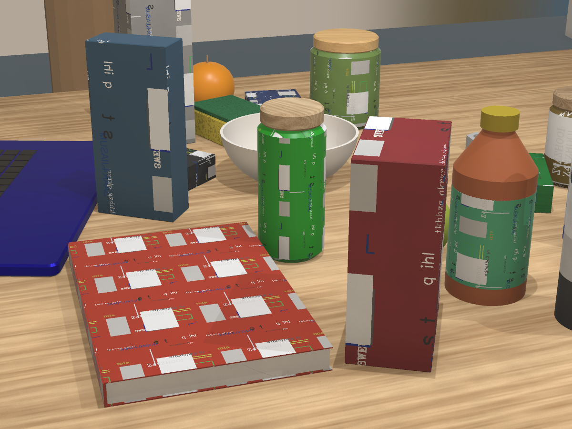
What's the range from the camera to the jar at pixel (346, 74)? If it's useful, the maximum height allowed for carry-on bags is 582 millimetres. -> 1203 millimetres.
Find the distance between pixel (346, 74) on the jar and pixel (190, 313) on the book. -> 539 millimetres.
